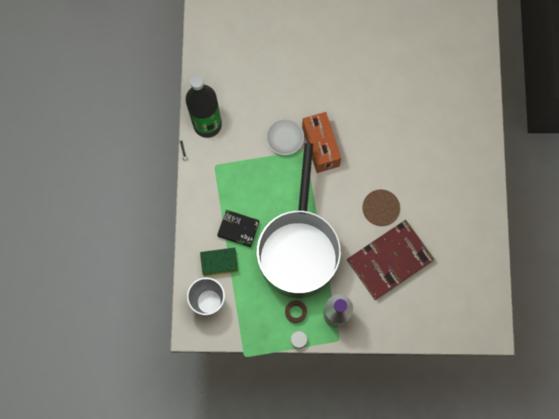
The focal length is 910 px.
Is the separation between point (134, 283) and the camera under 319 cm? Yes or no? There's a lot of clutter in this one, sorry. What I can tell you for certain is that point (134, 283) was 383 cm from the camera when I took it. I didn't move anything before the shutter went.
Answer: No.
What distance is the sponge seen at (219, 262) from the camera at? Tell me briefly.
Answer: 292 cm.
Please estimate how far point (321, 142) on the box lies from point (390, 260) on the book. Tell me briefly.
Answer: Straight line: 44 cm.
